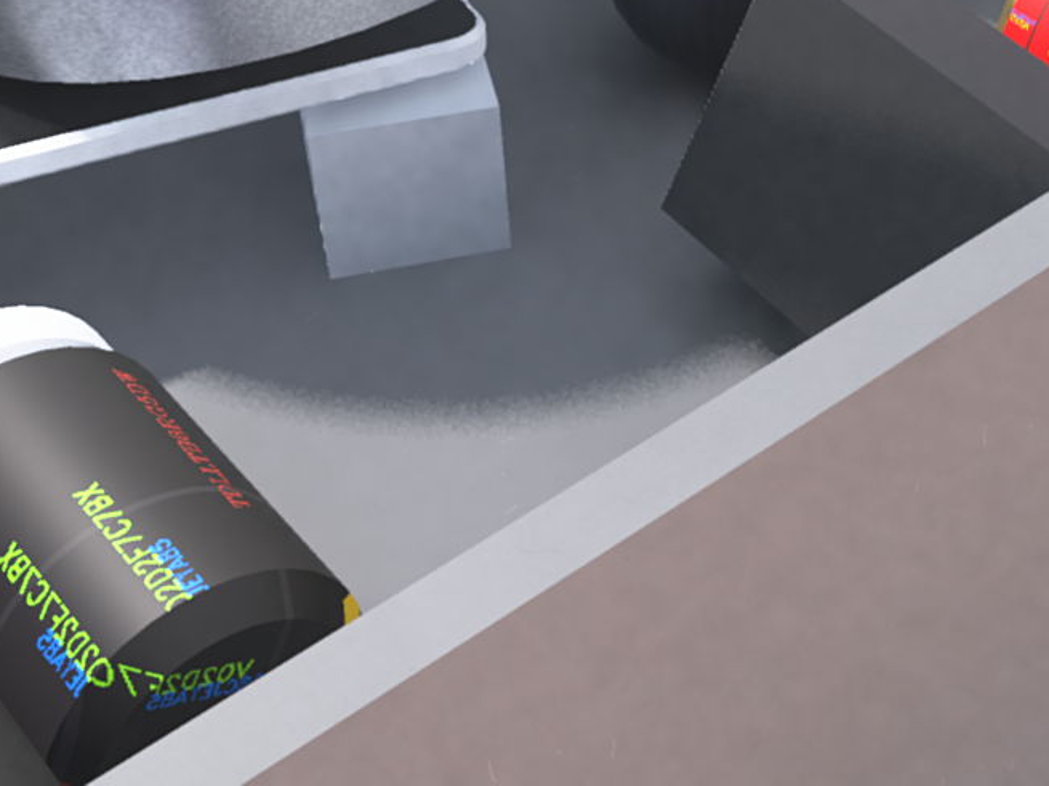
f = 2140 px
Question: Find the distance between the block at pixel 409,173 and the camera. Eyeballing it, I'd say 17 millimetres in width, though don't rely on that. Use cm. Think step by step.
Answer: Physical size ≈ 4.3 cm
Endpoints: (312, 184), (501, 149)
Apparent size = sqrt((501 - 312)^2 + (184 - 149)^2) = 192 px
Depth = focal length * physical size / apparent size = 2140 * 4.3 / 192 = 47.9 cm
